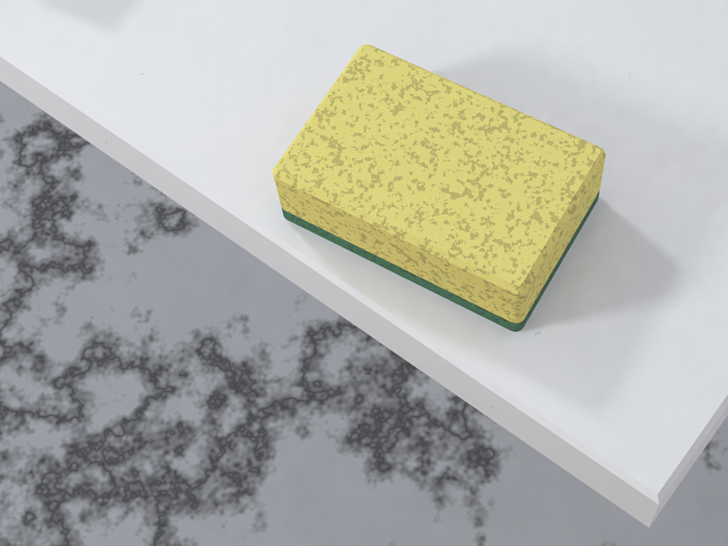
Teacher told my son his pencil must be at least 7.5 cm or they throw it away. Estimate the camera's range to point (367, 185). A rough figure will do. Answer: roughly 45 cm
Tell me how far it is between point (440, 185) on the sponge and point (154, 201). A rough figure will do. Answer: roughly 97 cm
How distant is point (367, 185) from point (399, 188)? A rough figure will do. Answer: roughly 1 cm
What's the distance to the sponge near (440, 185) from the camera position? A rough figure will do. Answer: roughly 45 cm
